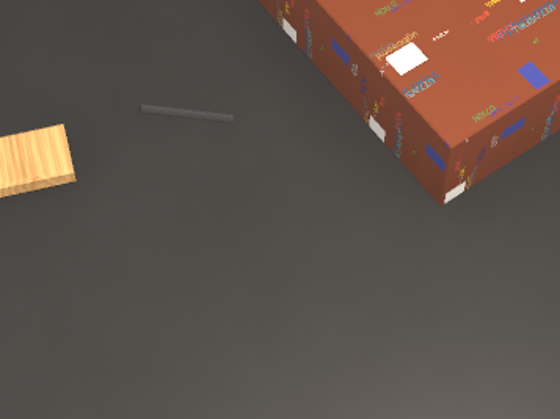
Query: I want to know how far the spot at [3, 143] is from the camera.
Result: 759mm from the camera.
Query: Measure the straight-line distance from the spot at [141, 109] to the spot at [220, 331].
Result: I'd say 132mm.
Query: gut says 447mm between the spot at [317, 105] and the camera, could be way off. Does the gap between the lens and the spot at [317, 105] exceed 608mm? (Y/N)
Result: Y
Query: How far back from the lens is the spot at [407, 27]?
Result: Approximately 741mm.
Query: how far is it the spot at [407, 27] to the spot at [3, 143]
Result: roughly 210mm
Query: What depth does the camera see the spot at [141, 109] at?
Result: Roughly 780mm.
